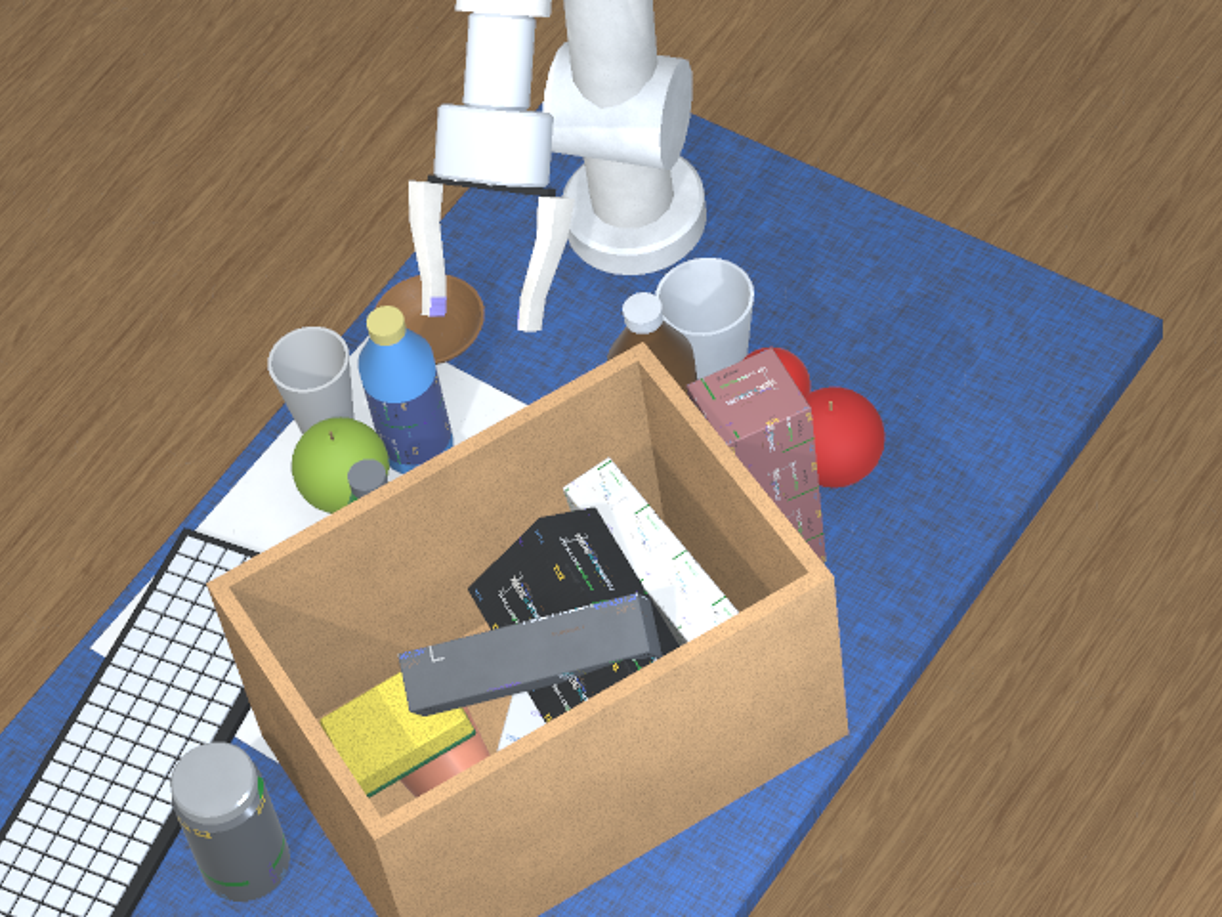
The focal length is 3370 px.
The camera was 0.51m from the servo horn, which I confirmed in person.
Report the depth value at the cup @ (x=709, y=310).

about 2.8m

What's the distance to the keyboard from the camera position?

about 2.65m

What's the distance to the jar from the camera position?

about 2.48m

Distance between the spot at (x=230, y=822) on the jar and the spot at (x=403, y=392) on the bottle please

about 0.4m

